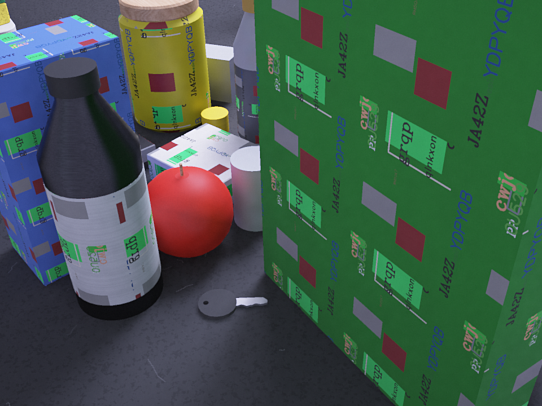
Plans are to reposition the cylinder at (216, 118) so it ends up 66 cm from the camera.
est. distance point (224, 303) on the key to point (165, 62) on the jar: 27.2 cm.
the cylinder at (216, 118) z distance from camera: 62.7 cm.
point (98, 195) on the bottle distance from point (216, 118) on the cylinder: 27.7 cm.
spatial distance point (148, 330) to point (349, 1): 25.8 cm.
